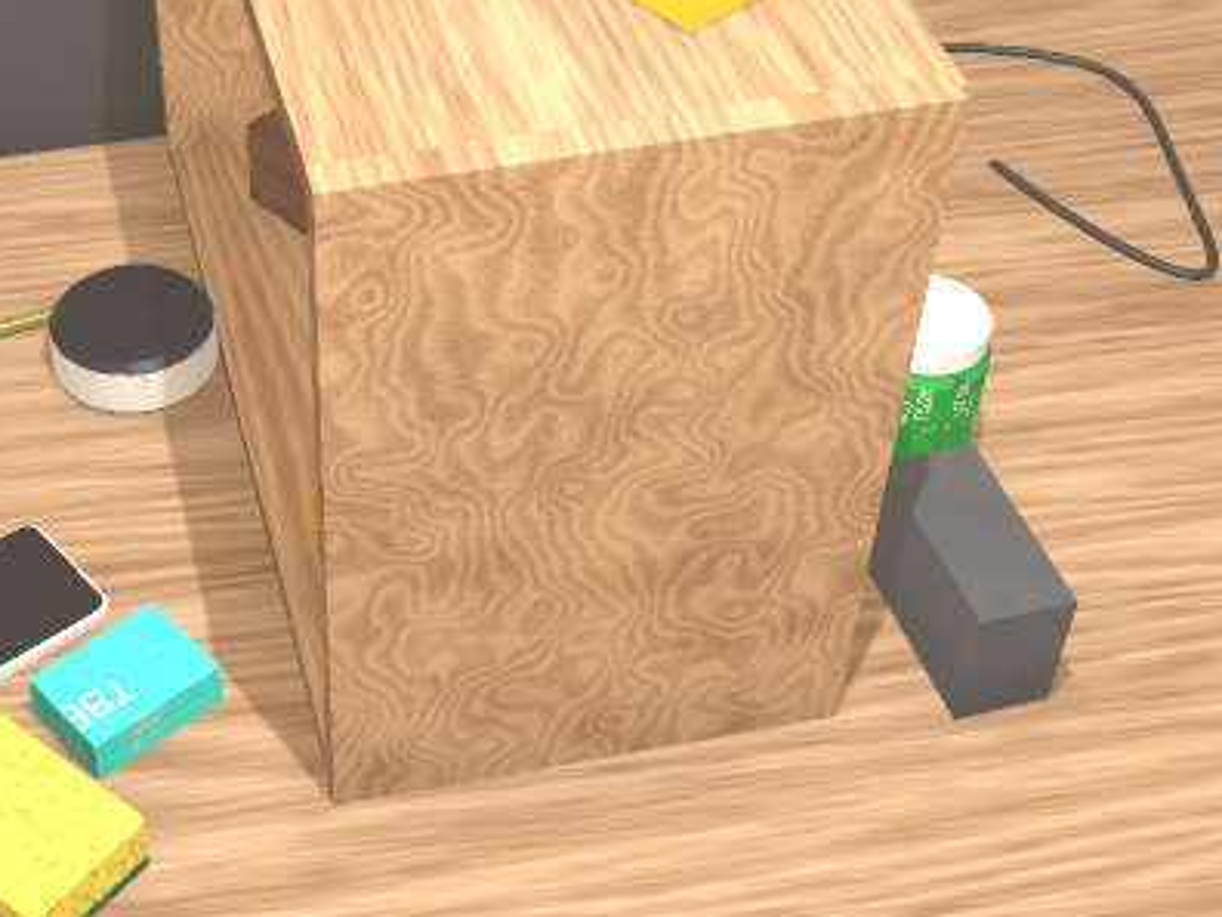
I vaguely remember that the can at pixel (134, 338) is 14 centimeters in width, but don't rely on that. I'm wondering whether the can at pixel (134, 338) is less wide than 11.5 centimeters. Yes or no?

Yes.

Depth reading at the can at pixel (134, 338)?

Approximately 111.6 centimeters.

